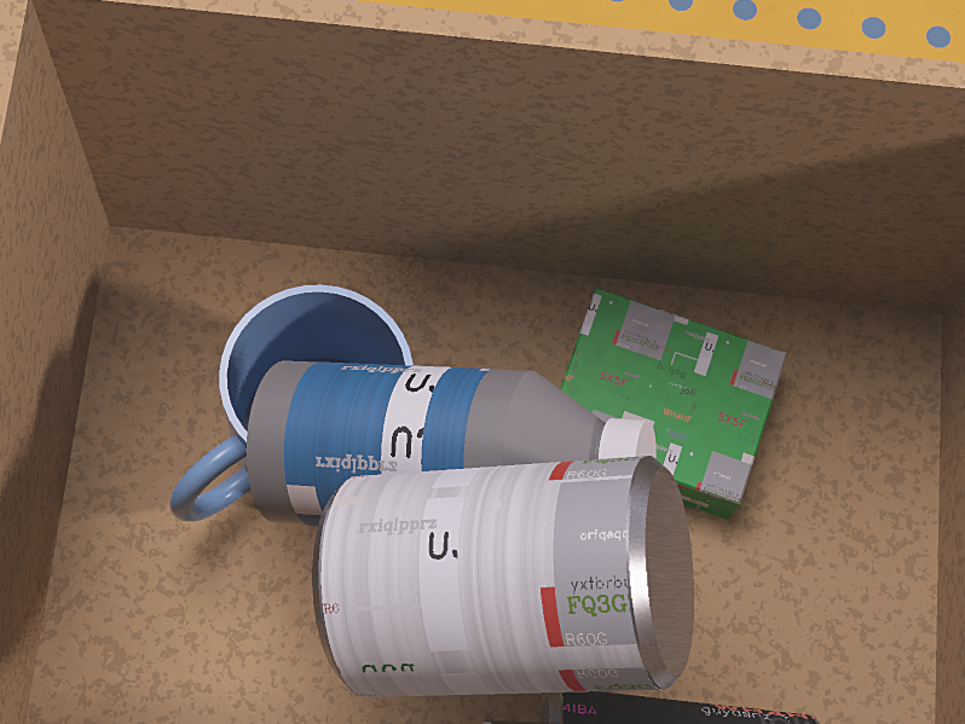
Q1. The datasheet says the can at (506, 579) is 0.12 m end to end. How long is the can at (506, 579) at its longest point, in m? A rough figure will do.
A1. 0.12

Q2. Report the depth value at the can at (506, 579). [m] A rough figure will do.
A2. 0.57

